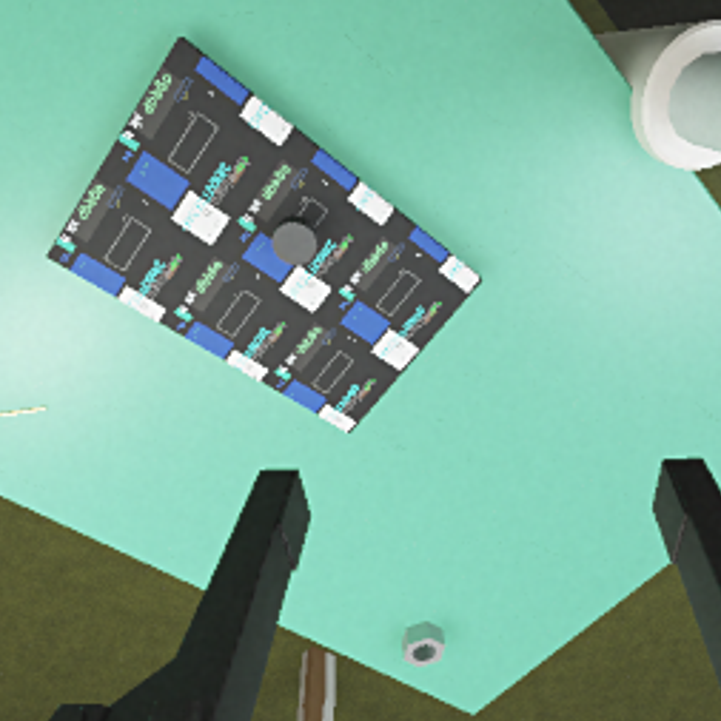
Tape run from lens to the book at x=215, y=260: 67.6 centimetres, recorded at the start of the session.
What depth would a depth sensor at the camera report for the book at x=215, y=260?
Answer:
67.6 centimetres
